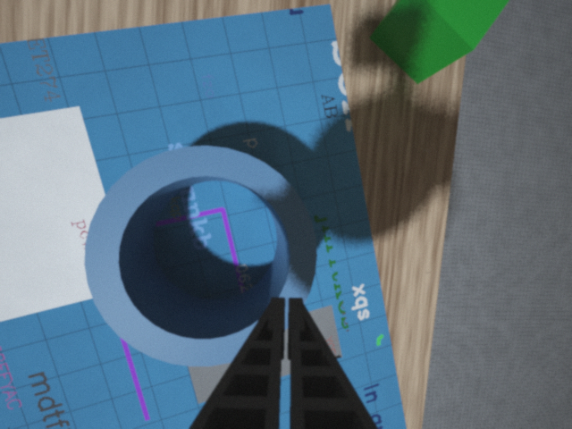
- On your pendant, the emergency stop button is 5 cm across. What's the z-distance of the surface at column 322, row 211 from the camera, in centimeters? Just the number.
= 18.1
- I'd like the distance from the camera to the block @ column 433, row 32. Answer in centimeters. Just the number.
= 14.7
